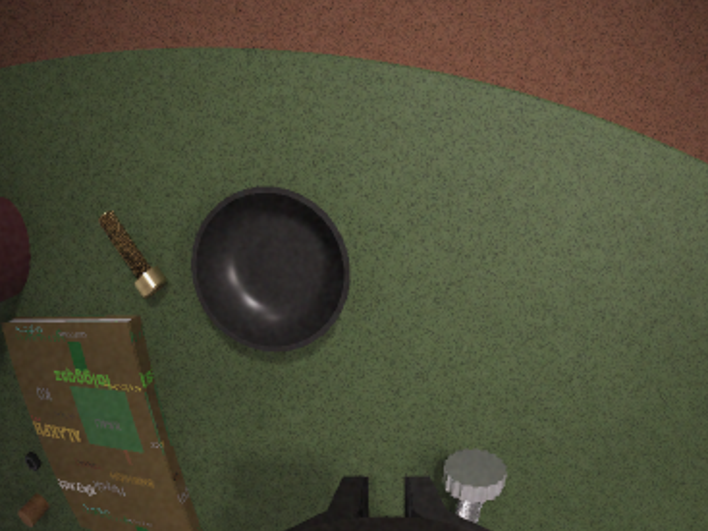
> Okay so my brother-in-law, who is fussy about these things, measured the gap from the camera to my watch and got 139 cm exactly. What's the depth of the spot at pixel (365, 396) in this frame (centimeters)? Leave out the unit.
24
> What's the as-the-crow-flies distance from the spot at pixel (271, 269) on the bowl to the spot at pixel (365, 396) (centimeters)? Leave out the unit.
9
